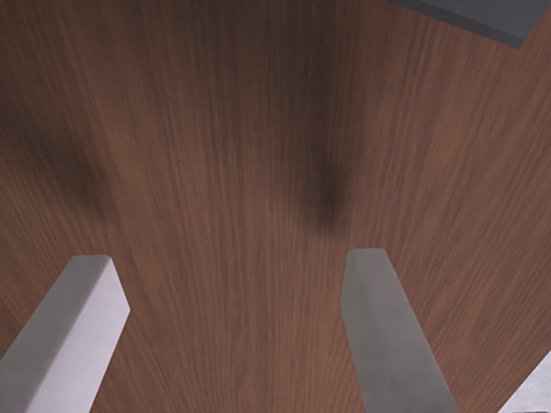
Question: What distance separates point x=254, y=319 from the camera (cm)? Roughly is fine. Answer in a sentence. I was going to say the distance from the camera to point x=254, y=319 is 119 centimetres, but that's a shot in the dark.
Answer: In camera coordinates, point x=254, y=319 has a depth of 15 centimetres.

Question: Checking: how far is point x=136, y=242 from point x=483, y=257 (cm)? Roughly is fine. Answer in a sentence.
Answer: Measured in 3D, the distance from point x=136, y=242 to point x=483, y=257 is 13 centimetres.

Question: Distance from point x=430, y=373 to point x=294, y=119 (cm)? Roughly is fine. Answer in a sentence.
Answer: Measured point to point, point x=294, y=119 and point x=430, y=373 are 7 centimetres apart.

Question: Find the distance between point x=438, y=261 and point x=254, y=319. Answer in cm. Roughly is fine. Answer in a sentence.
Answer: Measured in 3D, the distance from point x=438, y=261 to point x=254, y=319 is 8 centimetres.

